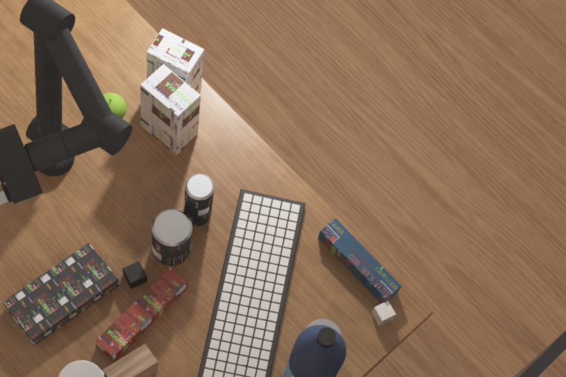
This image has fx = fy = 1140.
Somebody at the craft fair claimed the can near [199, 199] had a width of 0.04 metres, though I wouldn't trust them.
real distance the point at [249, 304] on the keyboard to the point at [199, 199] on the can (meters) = 0.22
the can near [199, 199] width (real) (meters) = 0.05
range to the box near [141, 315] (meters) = 2.08
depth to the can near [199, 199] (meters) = 2.08
